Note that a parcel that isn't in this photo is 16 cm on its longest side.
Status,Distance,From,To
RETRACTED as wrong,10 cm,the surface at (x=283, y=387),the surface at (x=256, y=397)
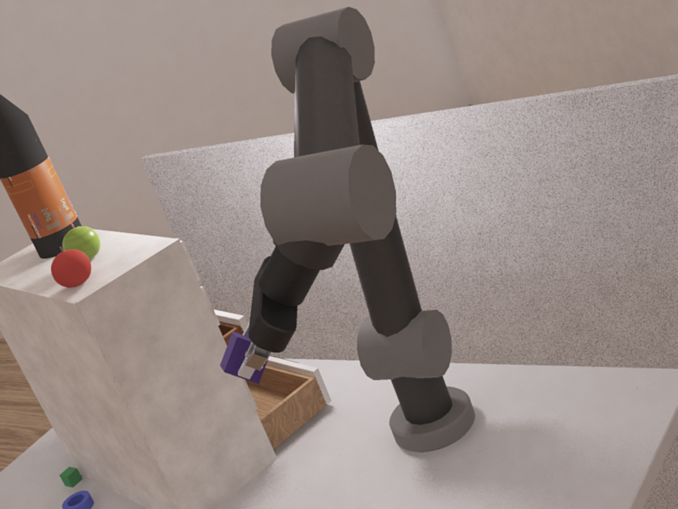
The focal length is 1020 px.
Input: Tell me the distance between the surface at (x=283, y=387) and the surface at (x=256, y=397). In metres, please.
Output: 0.07 m
